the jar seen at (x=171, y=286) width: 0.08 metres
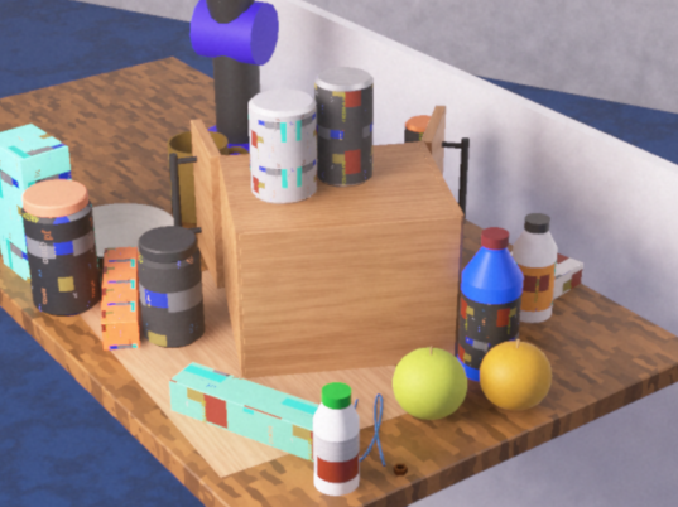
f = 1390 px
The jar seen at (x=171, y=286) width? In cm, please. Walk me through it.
True size ≈ 8.0 cm (from the question)
Answer: 8.0 cm
